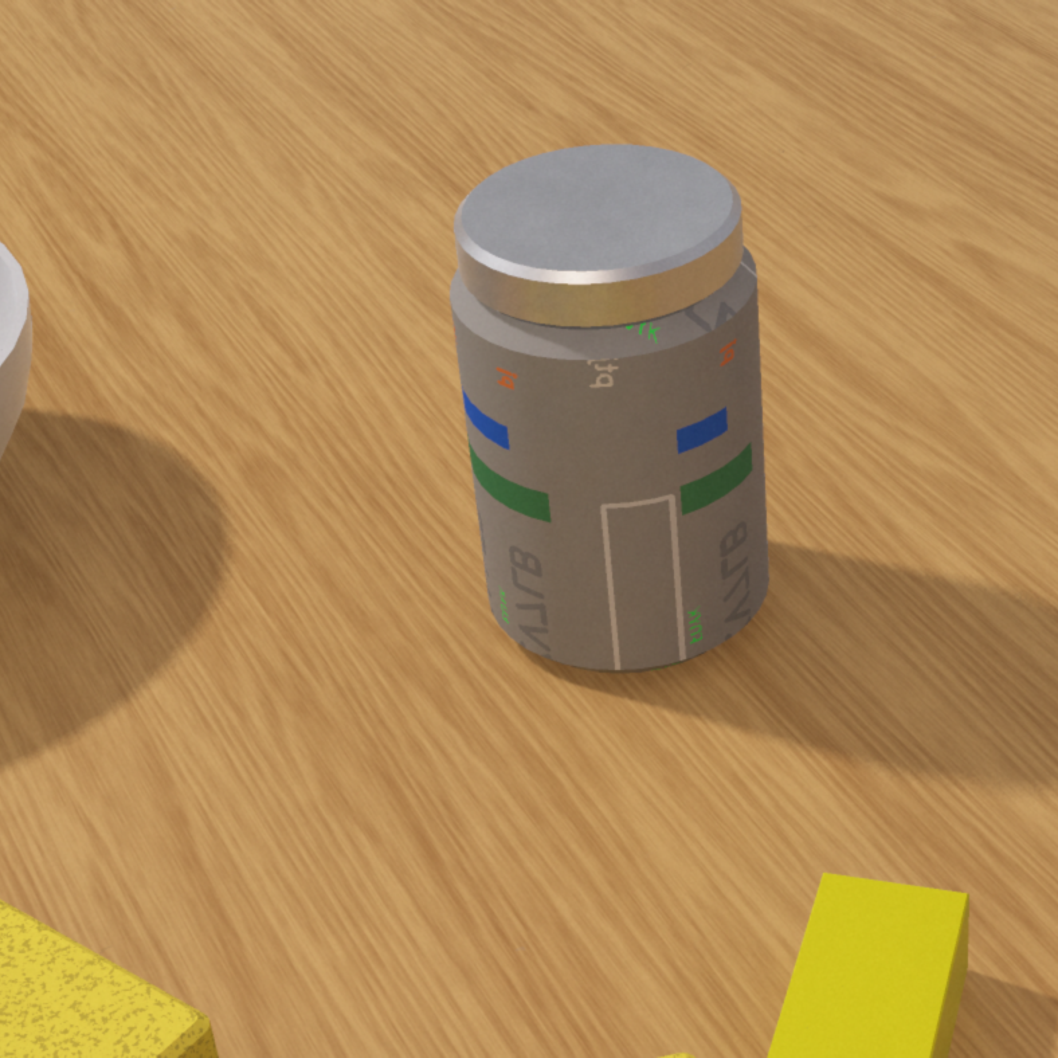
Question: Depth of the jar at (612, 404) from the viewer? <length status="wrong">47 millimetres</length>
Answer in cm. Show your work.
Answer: Actual span ≈ 12.9 cm
Endpoints: (596, 146), (623, 673)
Span in the image = √((623 - 596)² + (673 - 146)²) = 528 px
Focal length ≈ 2310 px
Depth = focal length × actual span / span in the image = 2310 × 12.9 / 528 = 56.4 cm
